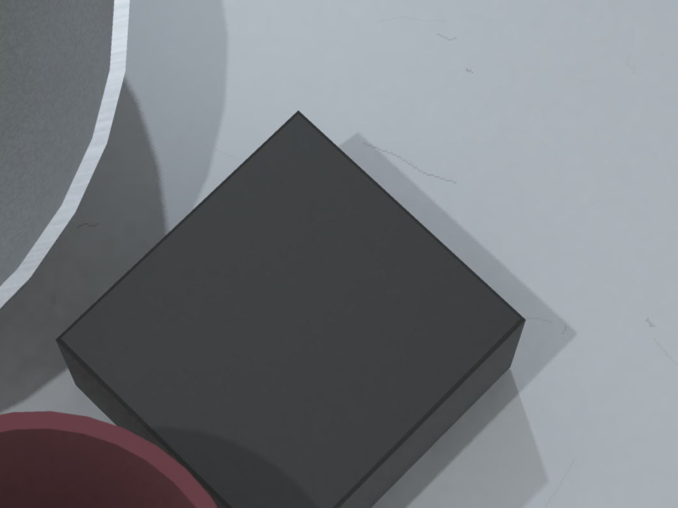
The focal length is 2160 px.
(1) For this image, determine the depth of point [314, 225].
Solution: 42.5 cm from the camera.
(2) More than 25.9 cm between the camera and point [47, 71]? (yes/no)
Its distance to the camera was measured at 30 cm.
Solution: yes
